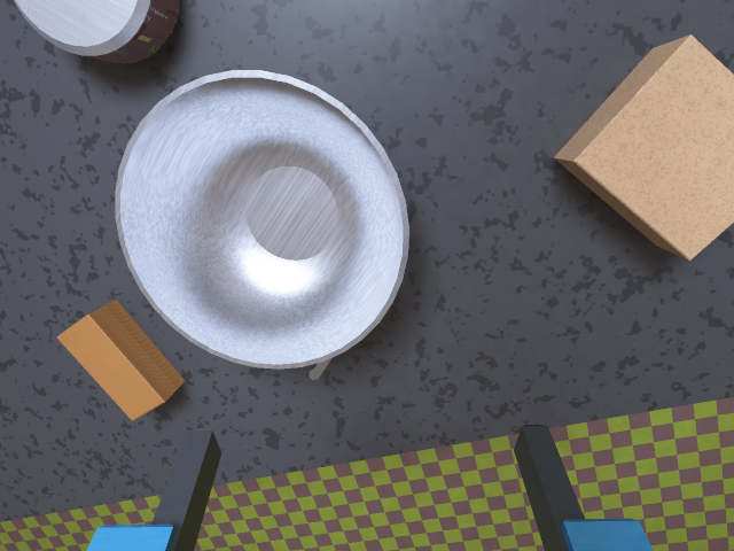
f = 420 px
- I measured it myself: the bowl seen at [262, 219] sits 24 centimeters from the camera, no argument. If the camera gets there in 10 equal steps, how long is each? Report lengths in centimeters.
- It works out to 2.4 centimeters.
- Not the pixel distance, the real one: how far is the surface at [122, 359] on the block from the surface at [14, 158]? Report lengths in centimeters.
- 13.4 centimeters
